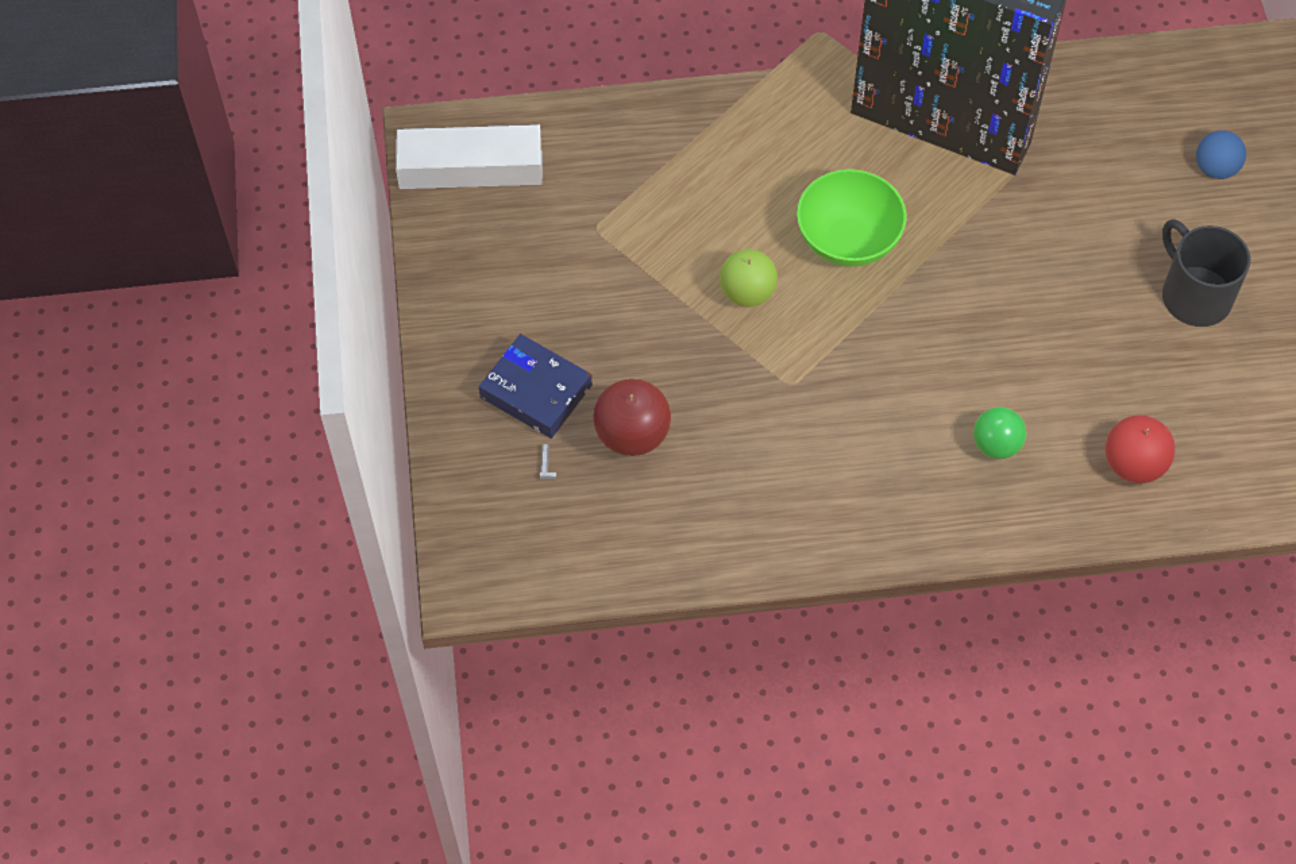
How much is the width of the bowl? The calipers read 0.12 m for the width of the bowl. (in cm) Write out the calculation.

Actual size = 12.0 cm, as given
Answer: 12.0 cm
